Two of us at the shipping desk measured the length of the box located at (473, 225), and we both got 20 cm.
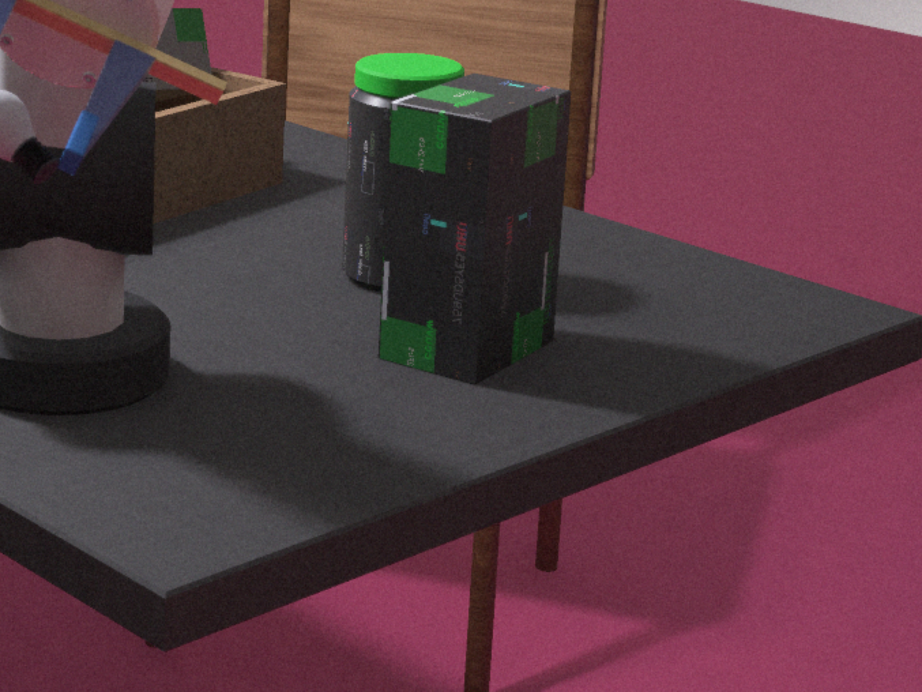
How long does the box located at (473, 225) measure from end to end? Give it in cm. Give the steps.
True span ≈ 20.0 cm, as given
There's nothing to calculate: the length is 20.0 cm.
